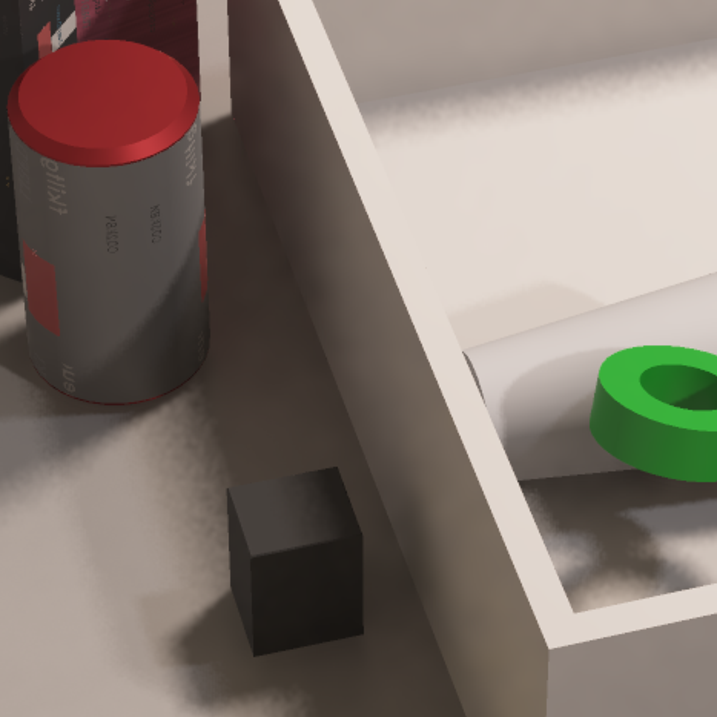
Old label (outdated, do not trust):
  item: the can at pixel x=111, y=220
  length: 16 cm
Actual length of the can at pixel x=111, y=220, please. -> About 13 cm
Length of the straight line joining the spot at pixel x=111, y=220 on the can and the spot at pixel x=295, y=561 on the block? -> About 14 cm
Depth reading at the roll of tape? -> About 125 cm
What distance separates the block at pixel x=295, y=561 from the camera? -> About 126 cm
